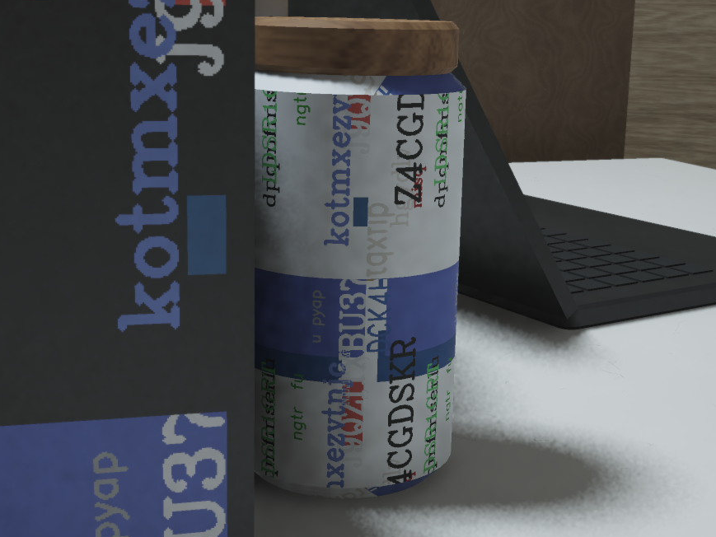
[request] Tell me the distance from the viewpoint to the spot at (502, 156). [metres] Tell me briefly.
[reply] Measured from the camera, the spot at (502, 156) is 0.505m away.
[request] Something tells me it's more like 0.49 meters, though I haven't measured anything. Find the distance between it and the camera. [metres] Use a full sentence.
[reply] The spot at (502, 156) has a depth from the camera of 0.505m.
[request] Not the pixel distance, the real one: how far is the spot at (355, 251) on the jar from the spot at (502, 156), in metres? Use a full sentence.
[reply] A string stretched from the spot at (355, 251) on the jar to the spot at (502, 156) would measure 0.185m.
